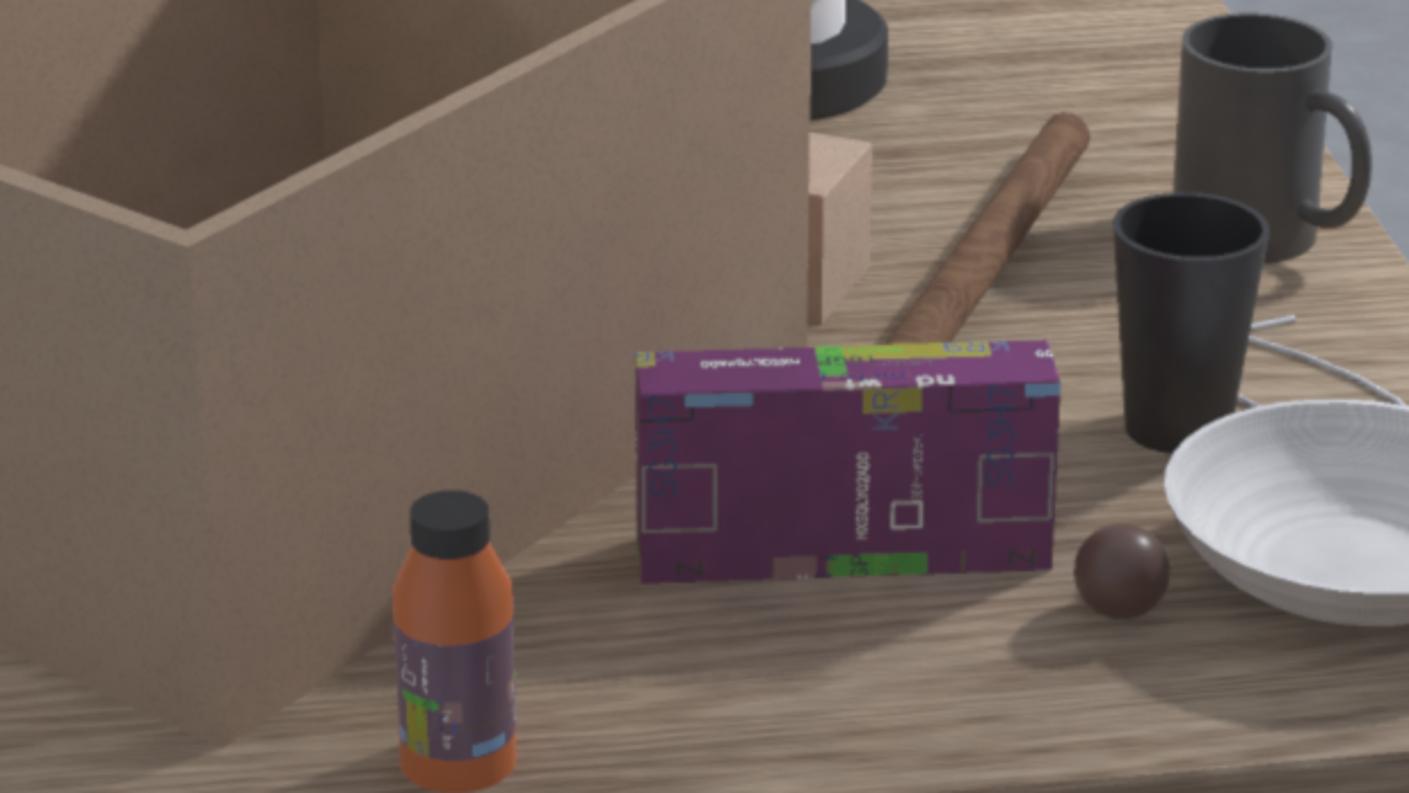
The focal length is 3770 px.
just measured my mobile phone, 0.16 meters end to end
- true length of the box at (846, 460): 0.2 meters
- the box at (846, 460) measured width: 0.1 meters
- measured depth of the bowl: 1.6 meters
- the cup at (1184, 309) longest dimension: 0.1 meters
